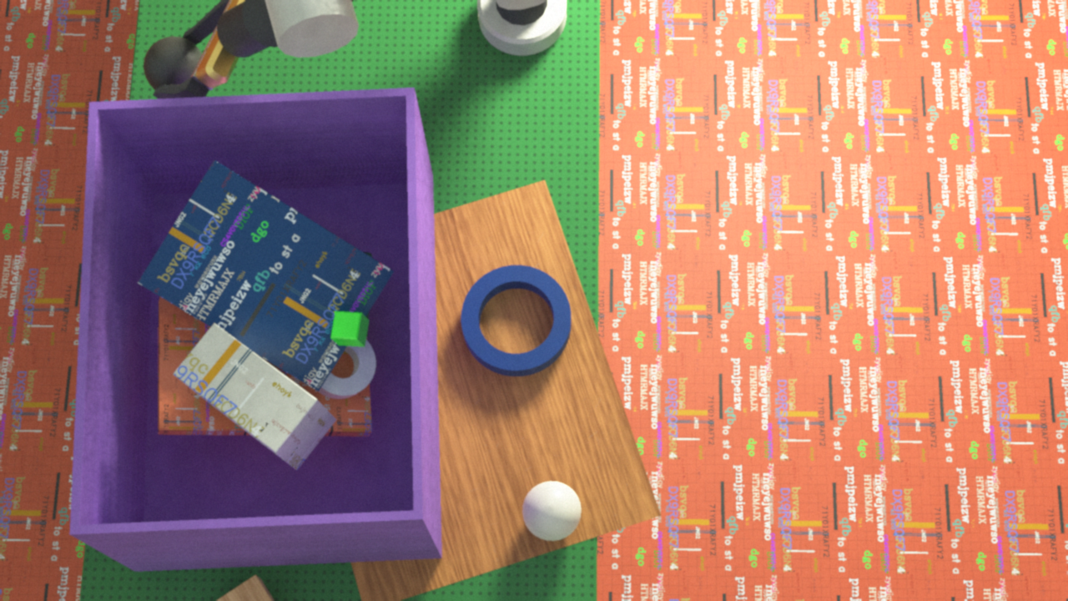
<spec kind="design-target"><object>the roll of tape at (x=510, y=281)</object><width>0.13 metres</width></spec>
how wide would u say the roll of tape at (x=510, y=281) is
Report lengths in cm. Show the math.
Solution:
Distance ≈ 164.4 cm
Edges: (461, 320), (571, 320)
Apparent size = 571 − 461 = 110 px
Focal length ≈ 1640 px
Real size = distance × apparent size ÷ focal length = 164.4 × 110 ÷ 1640 = 11.0 cm
